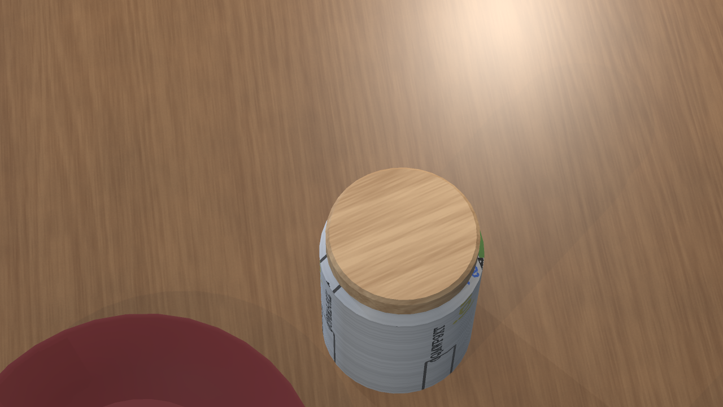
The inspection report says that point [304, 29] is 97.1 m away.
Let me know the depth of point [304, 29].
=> About 97.1 cm, going by the photo. Is 97.1 m a typo?
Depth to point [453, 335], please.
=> 80 cm
